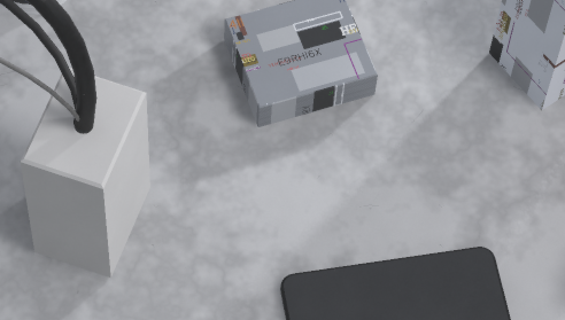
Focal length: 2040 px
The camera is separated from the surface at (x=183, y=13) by 1.52 m.
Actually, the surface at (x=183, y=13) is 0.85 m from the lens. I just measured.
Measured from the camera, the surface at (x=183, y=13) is 0.85 m away.
